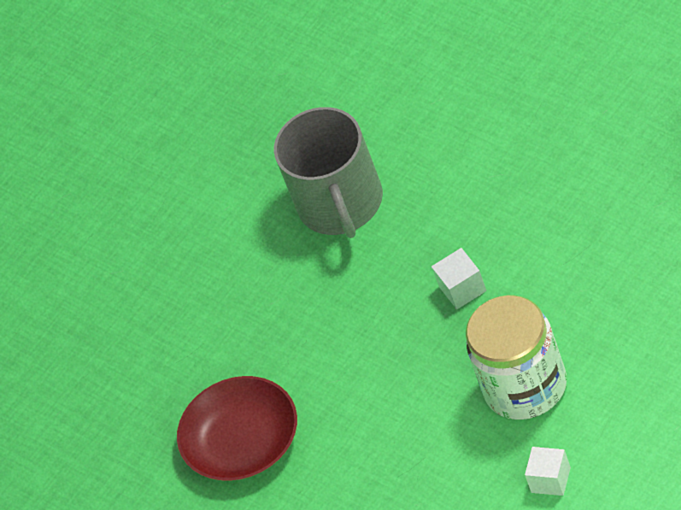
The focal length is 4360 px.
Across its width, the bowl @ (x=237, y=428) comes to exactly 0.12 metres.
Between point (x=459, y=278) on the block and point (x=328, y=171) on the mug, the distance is 0.23 metres.
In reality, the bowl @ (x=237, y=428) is 0.12 metres wide.
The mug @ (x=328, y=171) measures 0.09 metres across.
